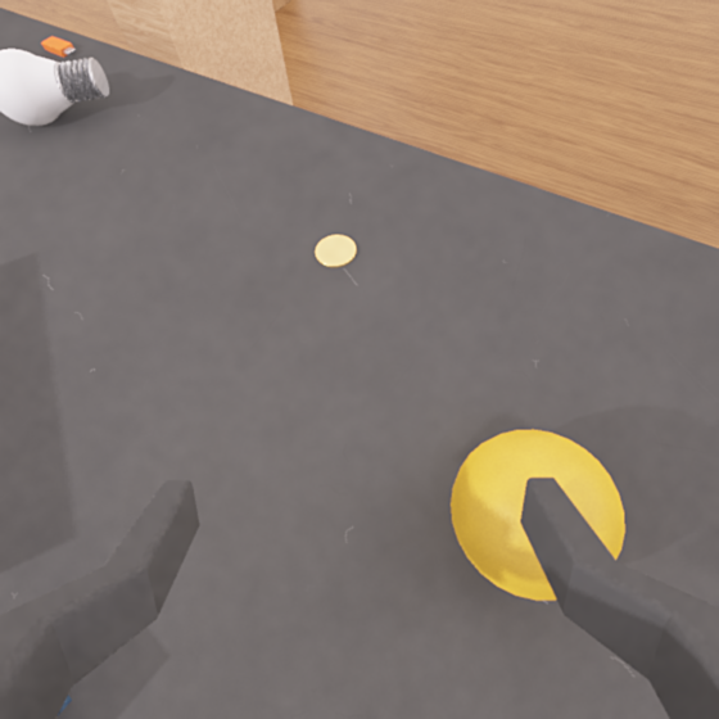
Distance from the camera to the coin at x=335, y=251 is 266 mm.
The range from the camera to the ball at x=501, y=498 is 143 mm.
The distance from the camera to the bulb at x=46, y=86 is 325 mm.
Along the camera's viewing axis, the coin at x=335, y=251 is 266 mm out.
